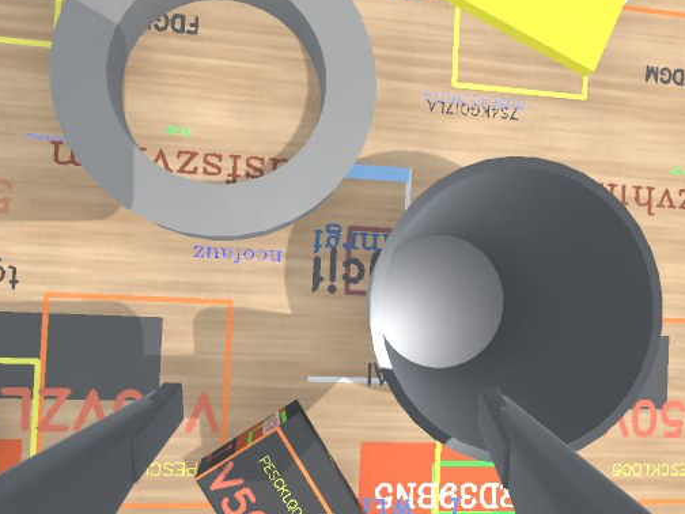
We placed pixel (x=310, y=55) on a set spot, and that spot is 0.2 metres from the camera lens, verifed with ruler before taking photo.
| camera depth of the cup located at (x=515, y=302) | 0.195 metres |
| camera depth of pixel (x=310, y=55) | 0.2 metres |
